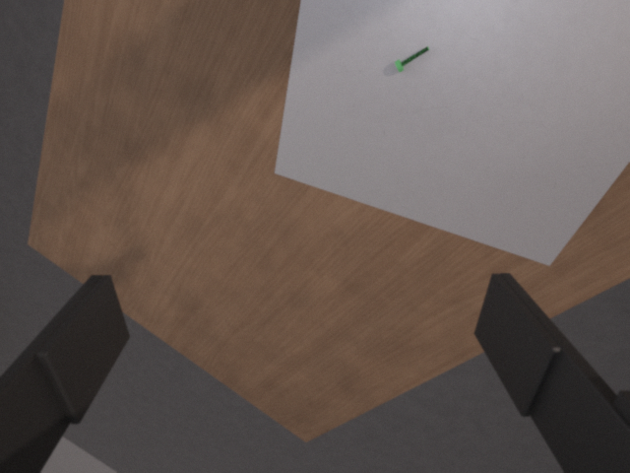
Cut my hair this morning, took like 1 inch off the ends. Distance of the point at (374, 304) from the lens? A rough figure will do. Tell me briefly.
Estimated at 18 inches.

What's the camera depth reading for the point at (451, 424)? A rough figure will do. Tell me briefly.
Estimated at 67 inches.

